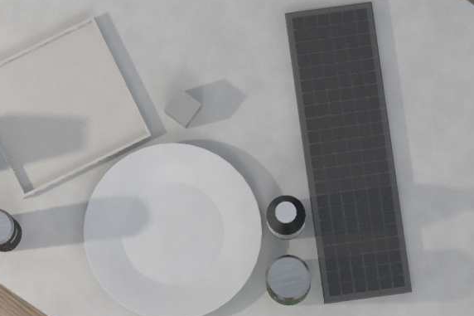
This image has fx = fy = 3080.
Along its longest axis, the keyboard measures 1.4ft.
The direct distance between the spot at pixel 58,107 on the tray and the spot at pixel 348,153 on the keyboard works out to 1.4ft.
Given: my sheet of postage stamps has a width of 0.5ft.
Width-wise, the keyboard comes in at 0.4ft.
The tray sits 14.9ft from the camera.
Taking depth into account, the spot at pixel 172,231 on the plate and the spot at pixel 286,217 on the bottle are 0.7ft apart.
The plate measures 0.9ft across.
